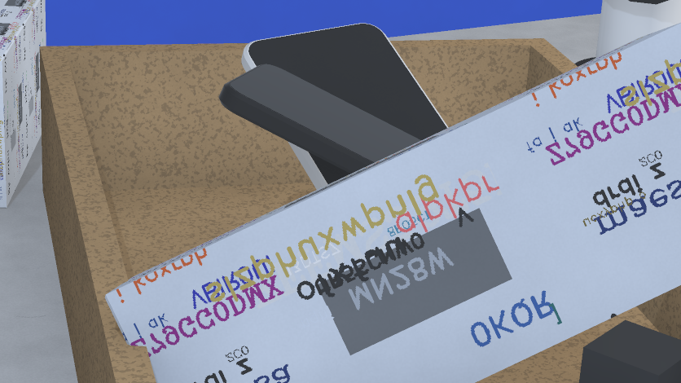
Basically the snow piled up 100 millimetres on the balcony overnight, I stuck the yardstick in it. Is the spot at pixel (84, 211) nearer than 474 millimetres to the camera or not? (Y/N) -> N
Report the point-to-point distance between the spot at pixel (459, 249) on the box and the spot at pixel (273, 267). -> ~58 millimetres
